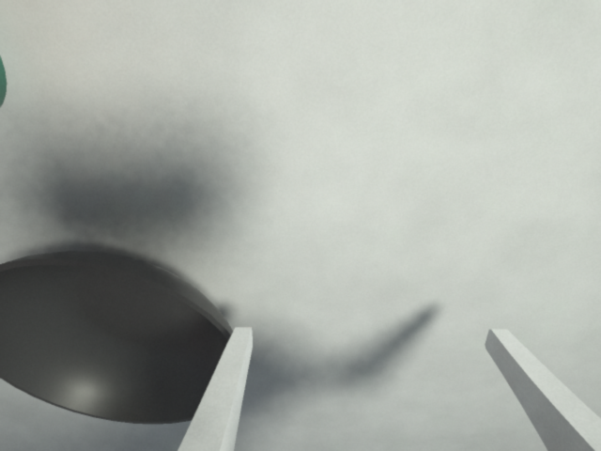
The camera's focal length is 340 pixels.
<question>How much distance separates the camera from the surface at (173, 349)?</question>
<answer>0.206 m</answer>
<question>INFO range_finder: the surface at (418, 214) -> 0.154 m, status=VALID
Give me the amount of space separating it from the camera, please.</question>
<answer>0.154 m</answer>
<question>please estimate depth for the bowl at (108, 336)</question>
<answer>0.209 m</answer>
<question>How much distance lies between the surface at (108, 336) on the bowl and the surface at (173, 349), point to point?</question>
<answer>0.04 m</answer>
